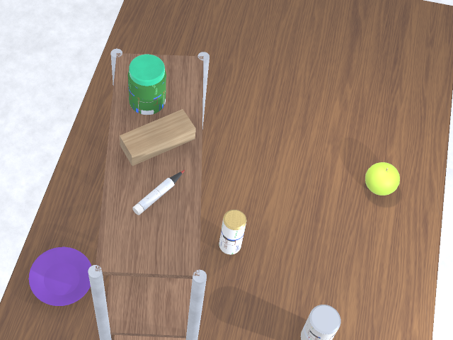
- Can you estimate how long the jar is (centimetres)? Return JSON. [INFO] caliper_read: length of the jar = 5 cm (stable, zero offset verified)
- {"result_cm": 5}
